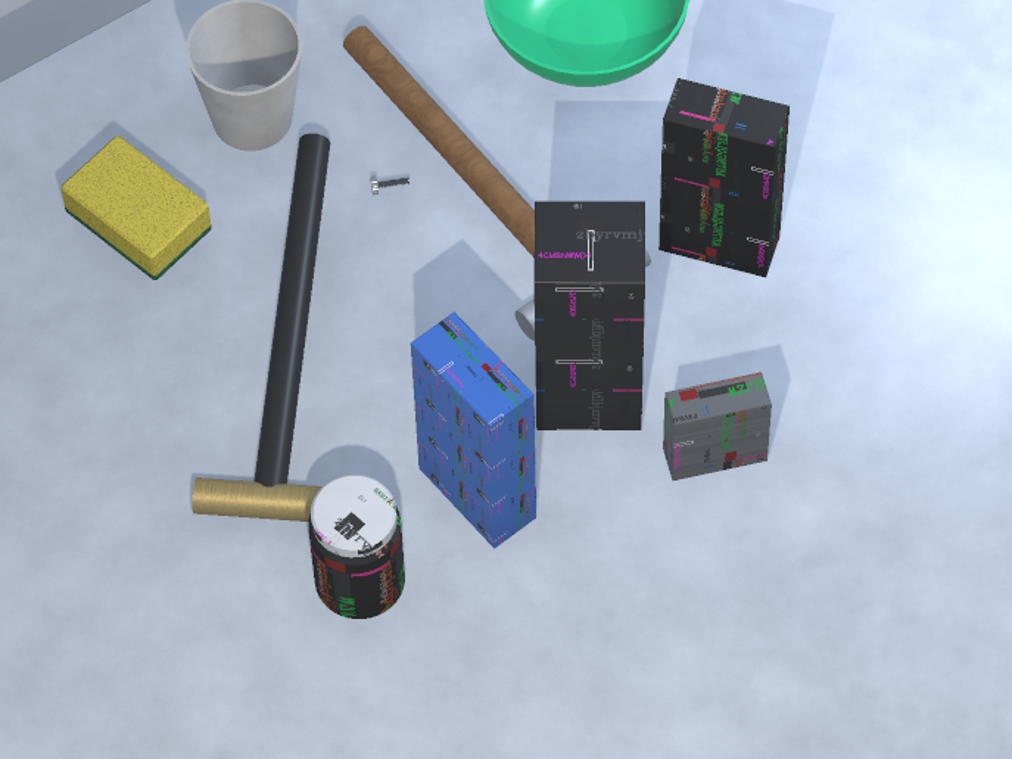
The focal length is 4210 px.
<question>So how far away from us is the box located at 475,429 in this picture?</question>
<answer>Approximately 2.97 meters</answer>
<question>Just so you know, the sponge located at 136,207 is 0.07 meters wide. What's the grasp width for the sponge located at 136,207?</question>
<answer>0.07 meters</answer>
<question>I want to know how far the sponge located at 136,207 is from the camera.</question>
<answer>Approximately 3.15 meters</answer>
